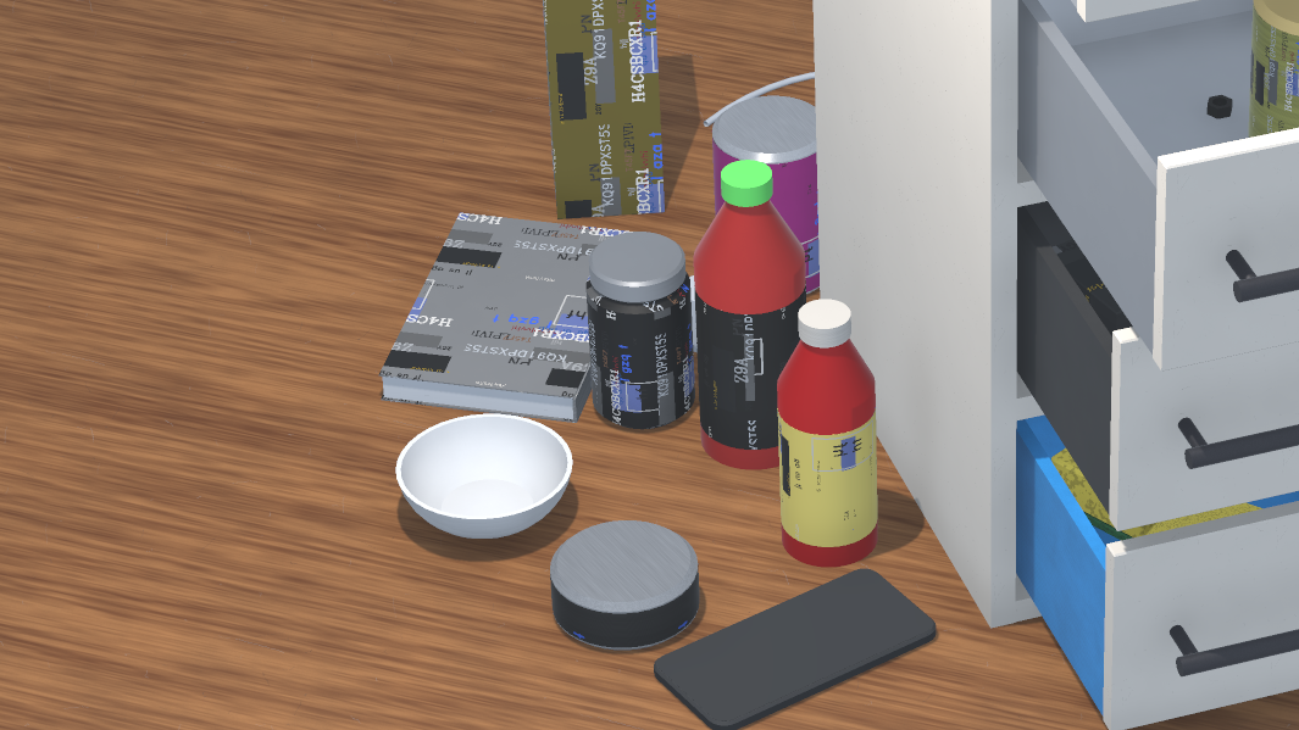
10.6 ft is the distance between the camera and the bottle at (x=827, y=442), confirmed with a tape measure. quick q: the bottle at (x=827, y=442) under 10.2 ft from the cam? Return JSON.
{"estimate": false}
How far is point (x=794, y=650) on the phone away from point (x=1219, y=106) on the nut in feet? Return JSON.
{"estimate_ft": 1.4}
